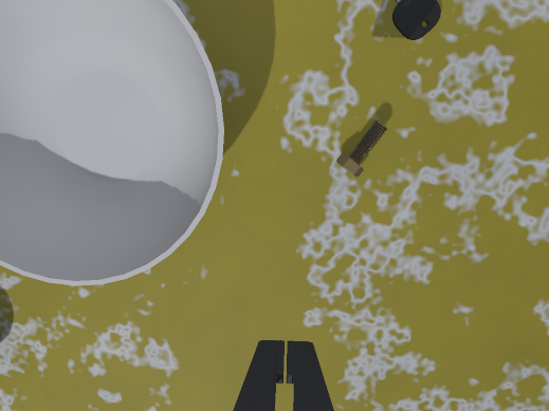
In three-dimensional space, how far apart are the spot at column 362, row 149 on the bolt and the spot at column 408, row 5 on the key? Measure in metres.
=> 0.088
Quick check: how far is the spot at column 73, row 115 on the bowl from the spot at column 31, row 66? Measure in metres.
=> 0.036
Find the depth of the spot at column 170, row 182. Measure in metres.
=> 0.233
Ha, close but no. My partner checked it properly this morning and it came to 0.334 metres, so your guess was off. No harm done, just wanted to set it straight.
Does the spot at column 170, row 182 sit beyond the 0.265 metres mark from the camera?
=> yes
